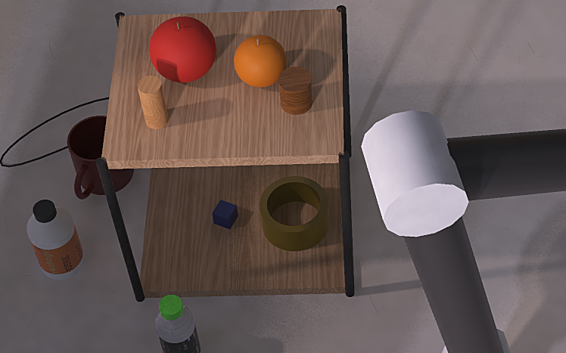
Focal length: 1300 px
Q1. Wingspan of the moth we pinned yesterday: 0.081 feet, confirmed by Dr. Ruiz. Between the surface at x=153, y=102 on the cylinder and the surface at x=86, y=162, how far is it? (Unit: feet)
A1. Around 1.2 feet, point to point.

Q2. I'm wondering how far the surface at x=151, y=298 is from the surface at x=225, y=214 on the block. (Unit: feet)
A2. My estimate is 0.5 feet.

